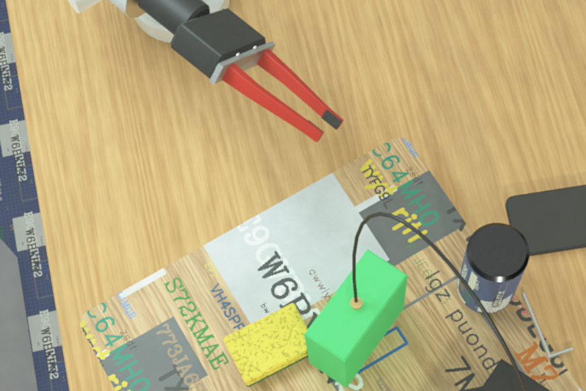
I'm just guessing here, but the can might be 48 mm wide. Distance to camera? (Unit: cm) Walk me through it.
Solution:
True size ≈ 6.3 cm
Edges: (465, 254), (520, 278)
Size in pixels = √((520 − 465)² + (278 − 254)²) = 60 px
Focal length ≈ 1070 px
Distance from the camera = focal length × true size / size in pixels = 1070 × 6.3 / 60 = 112.3 cm
